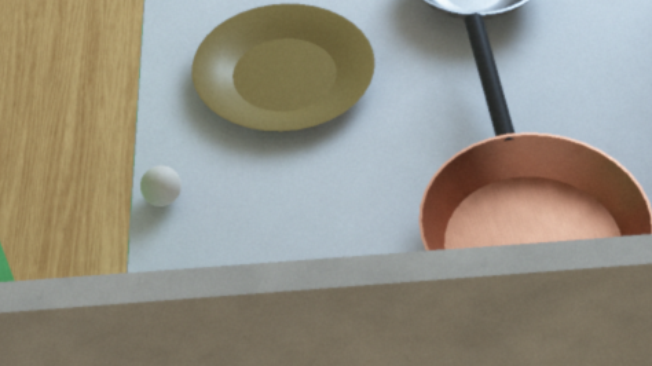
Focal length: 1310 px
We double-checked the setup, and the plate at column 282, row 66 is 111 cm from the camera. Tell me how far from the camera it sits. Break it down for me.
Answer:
Distance from the camera = 111.0 cm (your figure)
No estimate is needed, so the answer is 111.0 cm.
